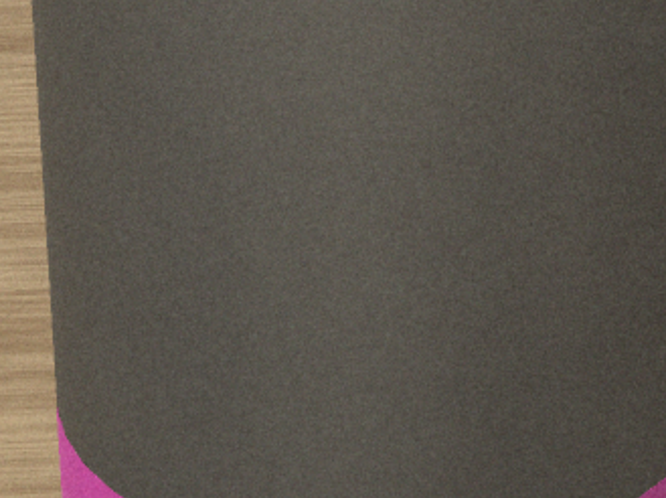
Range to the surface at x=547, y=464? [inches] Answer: about 24.4 inches
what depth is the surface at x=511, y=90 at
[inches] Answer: about 23.3 inches
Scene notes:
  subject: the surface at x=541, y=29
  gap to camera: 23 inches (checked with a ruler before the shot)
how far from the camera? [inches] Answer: 23 inches
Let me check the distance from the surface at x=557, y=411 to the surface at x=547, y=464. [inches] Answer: about 0.3 inches
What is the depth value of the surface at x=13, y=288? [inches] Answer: about 105.6 inches
